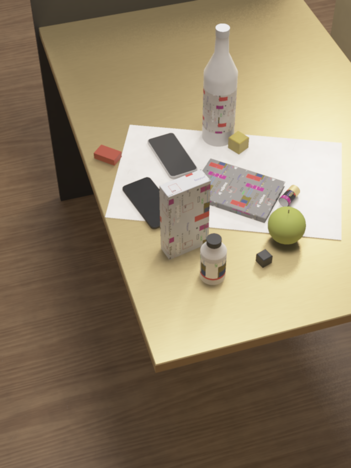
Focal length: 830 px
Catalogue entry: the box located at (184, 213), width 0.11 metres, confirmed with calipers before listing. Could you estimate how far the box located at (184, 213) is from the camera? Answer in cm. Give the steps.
Physical size: about 11.0 cm (as stated)
Edge pixels: (159, 215), (208, 214)
Size in the image = sqrt((208 - 159)^2 + (215 - 214)^2) = 49 px
Depth = focal length * physical size / size in the image = 830 * 11.0 / 49 = 186.3 cm
